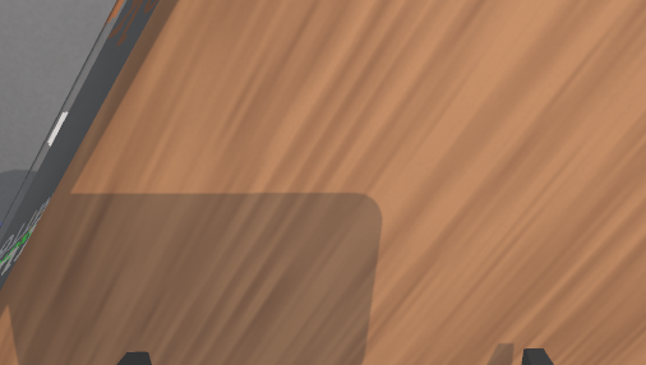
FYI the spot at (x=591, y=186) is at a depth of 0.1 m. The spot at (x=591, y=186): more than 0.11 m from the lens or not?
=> Nope.
